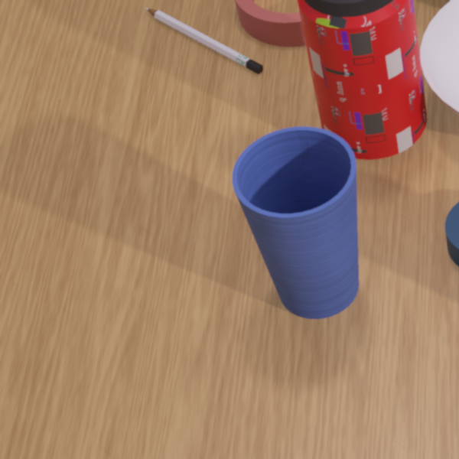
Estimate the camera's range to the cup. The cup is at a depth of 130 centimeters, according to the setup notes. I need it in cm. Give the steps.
Depth ≈ 130.0 cm, as given
So the depth is 130.0 cm.
